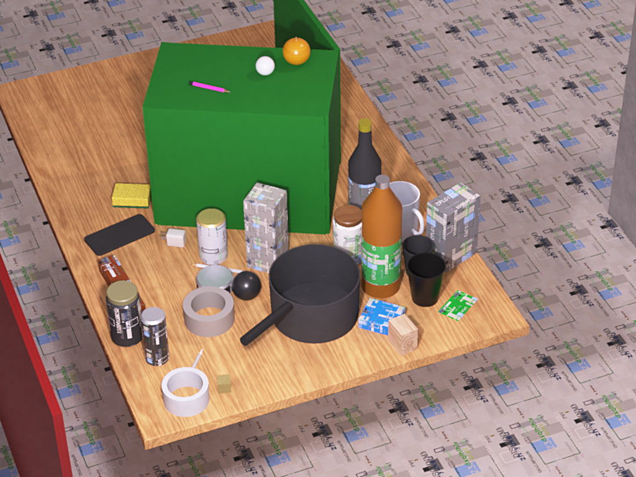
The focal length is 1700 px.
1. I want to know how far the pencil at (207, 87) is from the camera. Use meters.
Estimated at 3.83 m.
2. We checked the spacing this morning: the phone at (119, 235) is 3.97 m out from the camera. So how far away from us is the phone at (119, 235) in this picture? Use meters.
According to the information above, 3.97 m.
